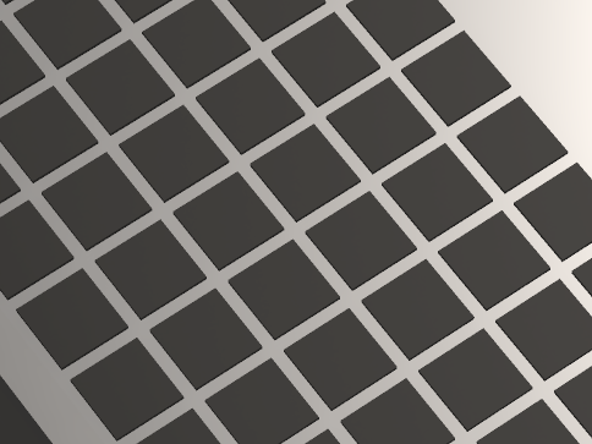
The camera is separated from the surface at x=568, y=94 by 86.4 cm.
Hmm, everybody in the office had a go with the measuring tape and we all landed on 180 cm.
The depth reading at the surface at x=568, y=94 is 180 cm.
